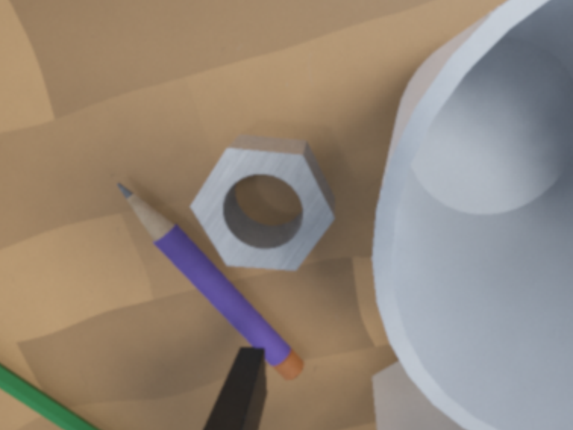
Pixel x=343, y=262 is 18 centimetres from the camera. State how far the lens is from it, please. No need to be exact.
According to the information above, 18 centimetres.
